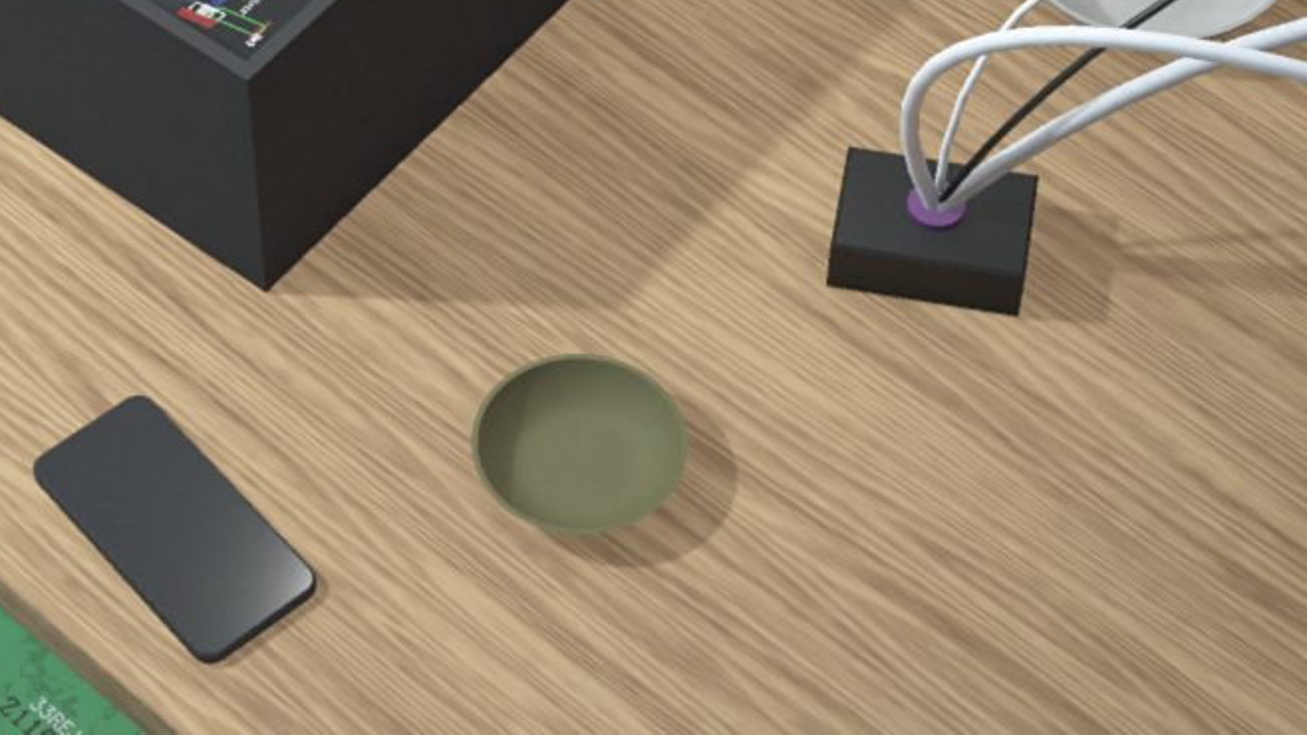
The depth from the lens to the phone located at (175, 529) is 176 centimeters.
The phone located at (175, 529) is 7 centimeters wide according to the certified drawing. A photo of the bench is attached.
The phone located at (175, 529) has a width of 7 centimeters.
